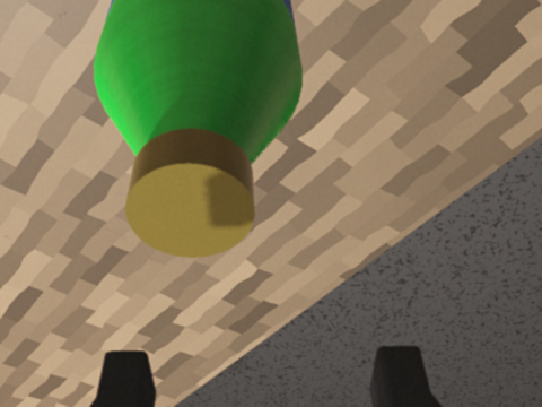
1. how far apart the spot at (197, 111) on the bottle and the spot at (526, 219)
152.6cm.
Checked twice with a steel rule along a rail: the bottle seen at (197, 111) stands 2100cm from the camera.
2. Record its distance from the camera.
It looks closer to 14.8cm, so I'd double-check that 2100cm.
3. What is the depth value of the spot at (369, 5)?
30.9cm.
